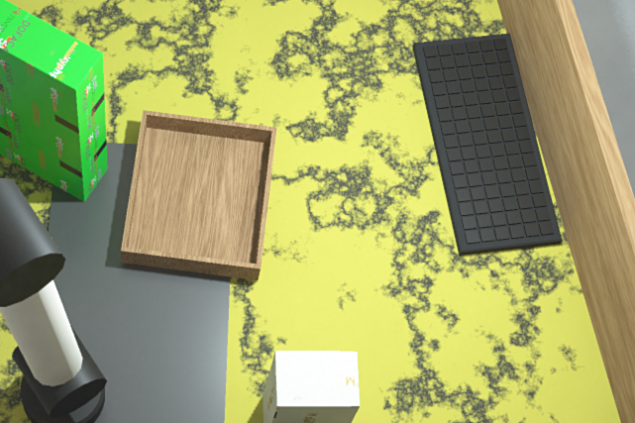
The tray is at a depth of 1.76 metres.
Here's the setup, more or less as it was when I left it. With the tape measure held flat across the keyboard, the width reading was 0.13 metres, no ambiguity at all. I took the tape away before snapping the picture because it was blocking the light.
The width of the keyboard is 0.13 metres.
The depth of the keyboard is 1.8 metres.
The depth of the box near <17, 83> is 1.57 metres.
